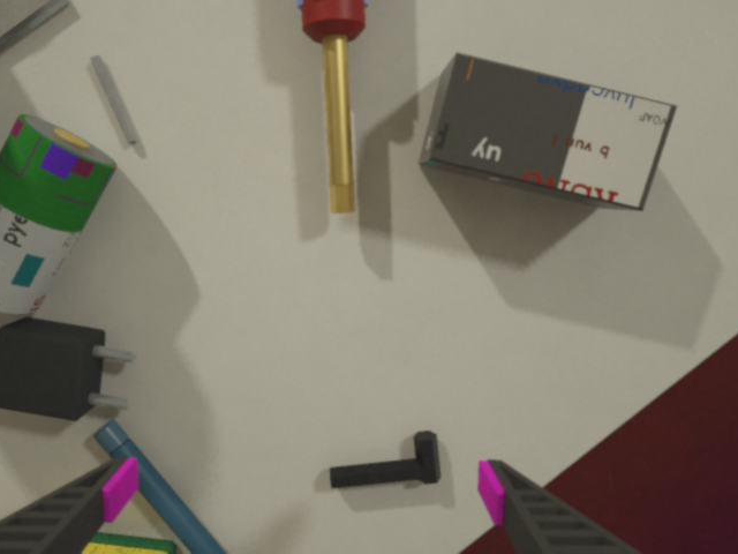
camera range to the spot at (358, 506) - 22 cm
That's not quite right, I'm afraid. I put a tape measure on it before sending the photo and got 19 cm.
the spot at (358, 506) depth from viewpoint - 19 cm
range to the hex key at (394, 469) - 18 cm
